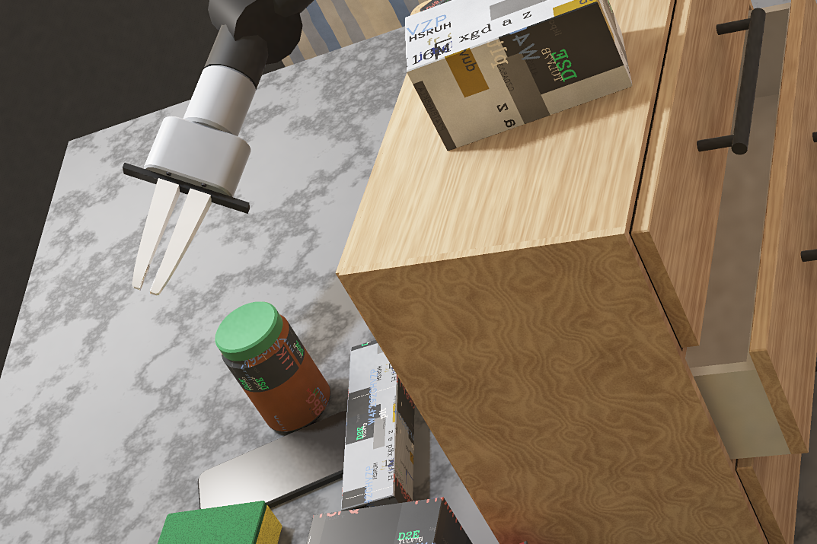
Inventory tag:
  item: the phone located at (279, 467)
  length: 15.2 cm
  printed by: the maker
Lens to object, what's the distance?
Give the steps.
Physical size = 15.2 cm (as stated)
Edges: (199, 506), (344, 443)
Size in the image = sqrt((344 - 199)^2 + (506 - 443)^2) = 158 px
Focal length: about 1730 px
Distance from the camera = focal length * physical size / size in the image = 1730 * 15.2 / 158 = 166.4 cm
